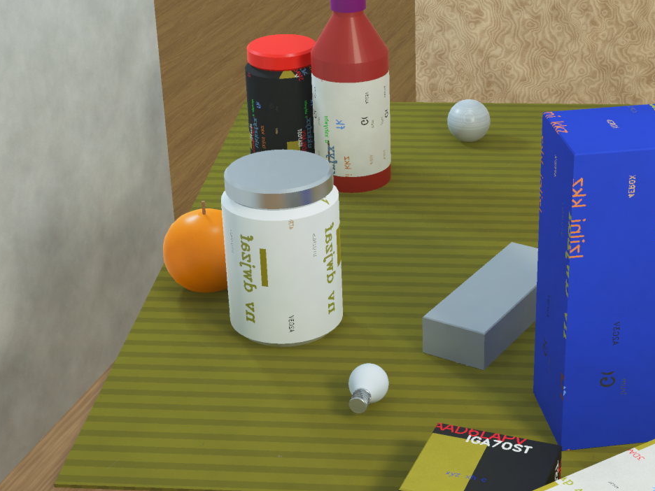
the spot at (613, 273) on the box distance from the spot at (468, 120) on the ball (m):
0.498
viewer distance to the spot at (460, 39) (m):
1.606
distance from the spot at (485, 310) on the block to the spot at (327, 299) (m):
0.109
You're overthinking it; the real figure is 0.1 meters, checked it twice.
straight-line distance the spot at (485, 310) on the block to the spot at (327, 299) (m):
0.1
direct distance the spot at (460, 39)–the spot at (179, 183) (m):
1.564
